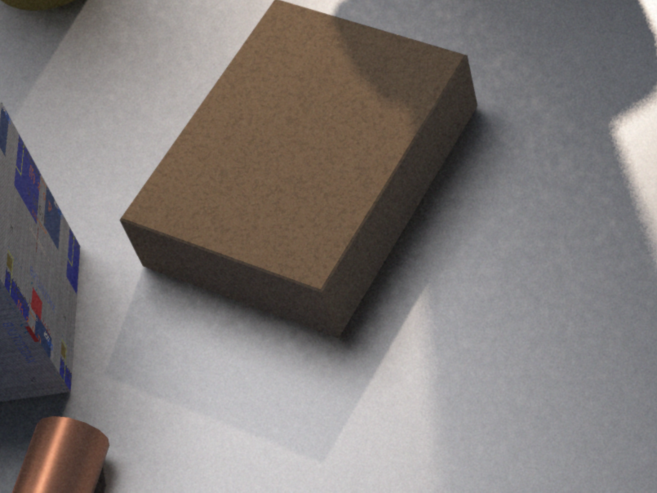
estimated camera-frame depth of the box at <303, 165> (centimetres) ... 67.7
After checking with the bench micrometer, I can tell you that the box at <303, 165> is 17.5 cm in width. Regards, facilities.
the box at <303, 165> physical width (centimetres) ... 17.5
